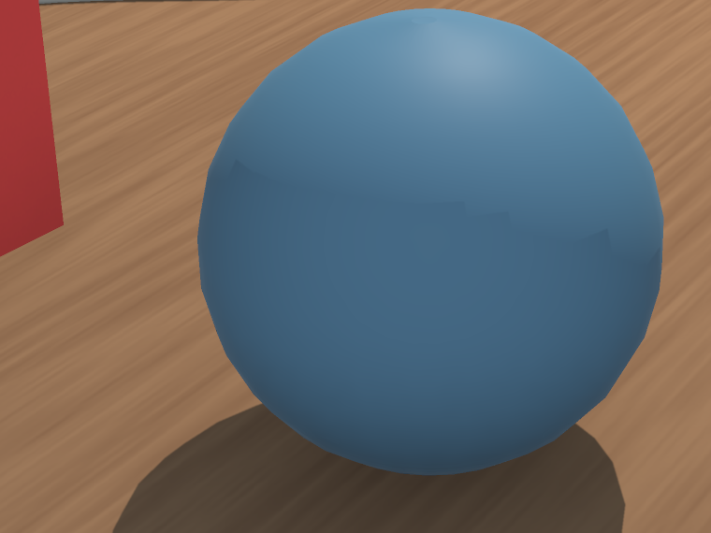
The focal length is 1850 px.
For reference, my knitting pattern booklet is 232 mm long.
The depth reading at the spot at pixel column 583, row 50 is 490 mm.
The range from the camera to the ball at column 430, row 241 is 258 mm.
